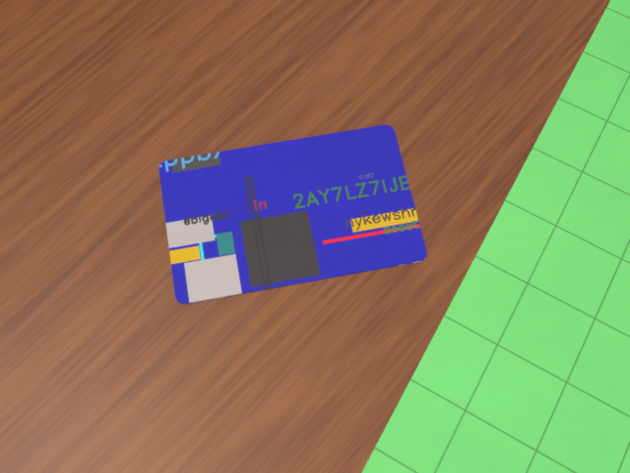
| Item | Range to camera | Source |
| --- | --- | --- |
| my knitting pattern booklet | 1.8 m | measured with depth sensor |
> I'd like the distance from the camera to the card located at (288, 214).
0.252 m
